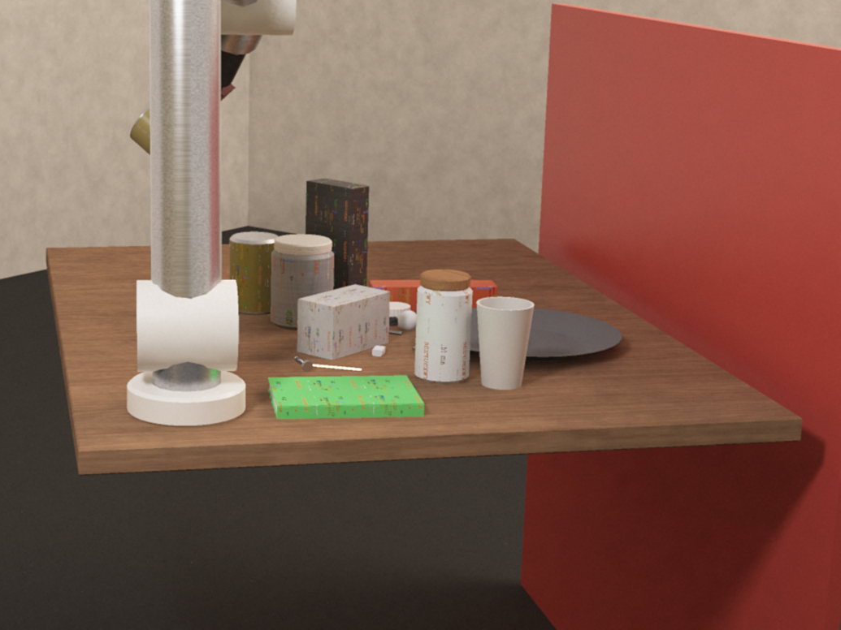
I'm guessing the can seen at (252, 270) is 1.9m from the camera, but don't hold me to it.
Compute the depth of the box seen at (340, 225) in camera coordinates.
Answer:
2.31m
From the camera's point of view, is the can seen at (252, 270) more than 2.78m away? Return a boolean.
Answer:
False
